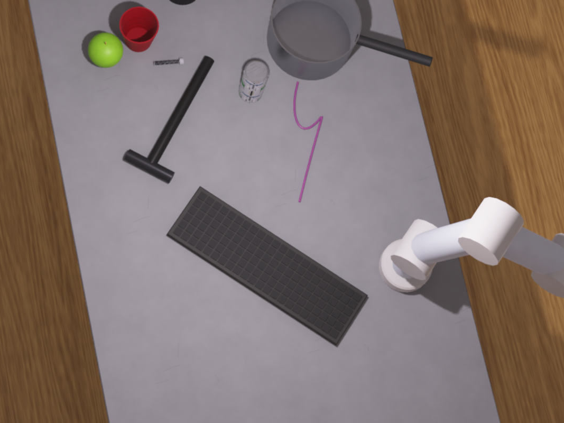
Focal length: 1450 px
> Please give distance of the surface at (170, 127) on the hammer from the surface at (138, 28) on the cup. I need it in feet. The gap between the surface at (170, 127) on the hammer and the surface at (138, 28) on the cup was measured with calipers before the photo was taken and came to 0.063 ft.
Roughly 0.8 ft. The 0.063 ft figure must have the wrong number or unit.
